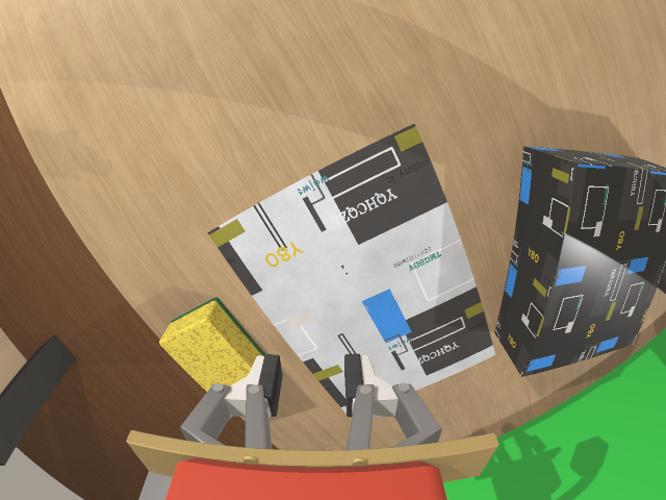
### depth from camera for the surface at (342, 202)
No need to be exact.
29 centimetres.

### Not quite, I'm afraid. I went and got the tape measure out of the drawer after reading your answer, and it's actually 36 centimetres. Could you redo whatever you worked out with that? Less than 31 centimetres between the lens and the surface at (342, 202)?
No.

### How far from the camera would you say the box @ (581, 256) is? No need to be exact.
28 centimetres.

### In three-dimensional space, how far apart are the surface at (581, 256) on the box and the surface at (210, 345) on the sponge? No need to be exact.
44 centimetres.

